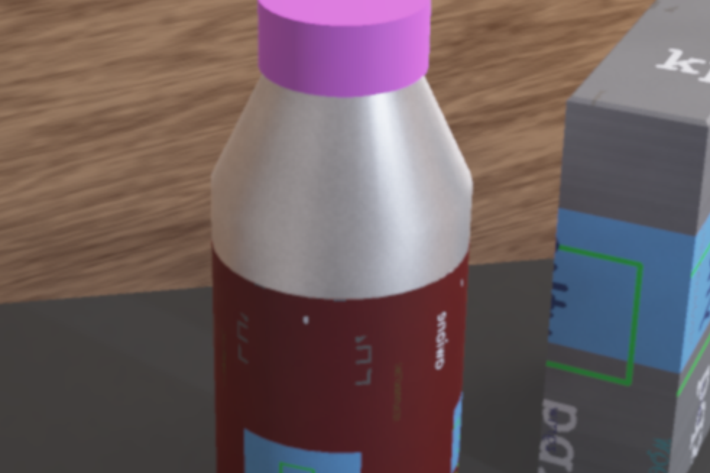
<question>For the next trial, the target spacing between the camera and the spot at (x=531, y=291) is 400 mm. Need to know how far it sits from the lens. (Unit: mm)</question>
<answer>~459 mm.</answer>
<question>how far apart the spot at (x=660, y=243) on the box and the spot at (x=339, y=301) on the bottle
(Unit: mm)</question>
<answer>~70 mm.</answer>
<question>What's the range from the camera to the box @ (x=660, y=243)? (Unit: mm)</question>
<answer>~348 mm.</answer>
